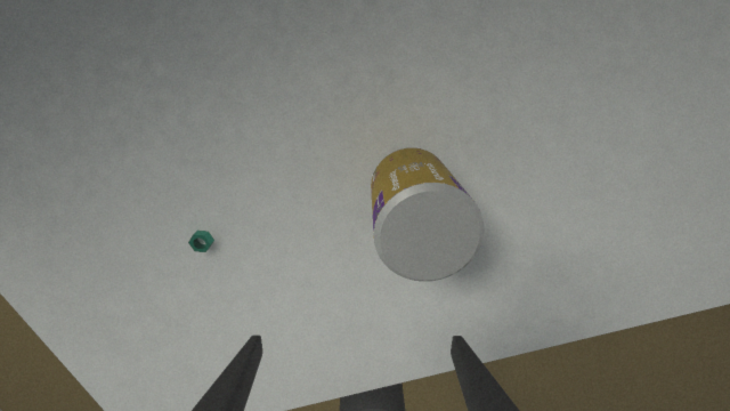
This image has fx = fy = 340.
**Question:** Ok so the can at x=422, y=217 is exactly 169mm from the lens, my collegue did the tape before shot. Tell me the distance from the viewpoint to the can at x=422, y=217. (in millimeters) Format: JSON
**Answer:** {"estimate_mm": 169}

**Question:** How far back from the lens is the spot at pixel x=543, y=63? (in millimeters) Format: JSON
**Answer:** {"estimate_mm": 221}

